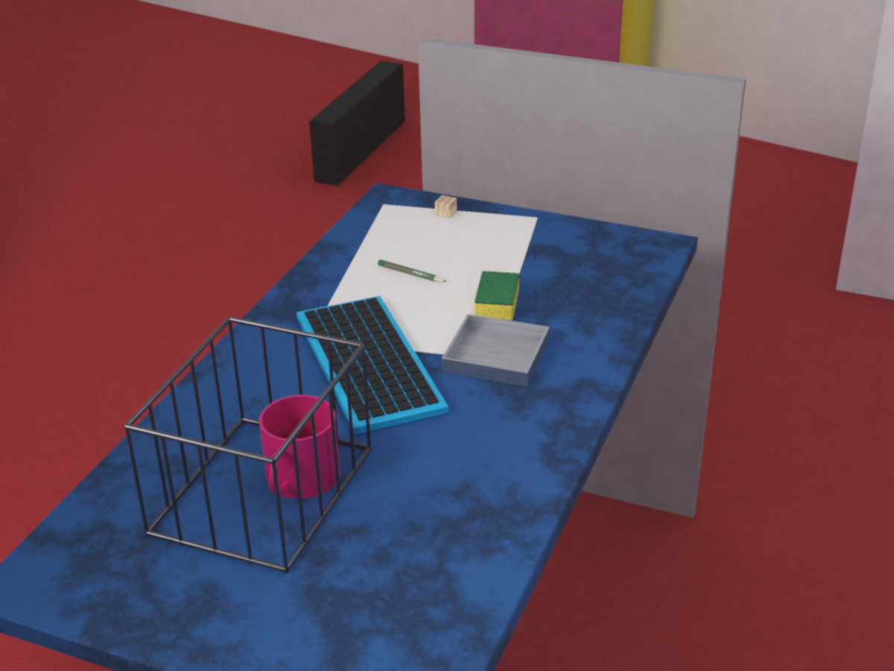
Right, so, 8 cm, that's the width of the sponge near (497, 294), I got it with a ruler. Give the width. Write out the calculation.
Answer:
Physical size ~ 8.0 cm (as stated)
So the width is 8.0 cm.
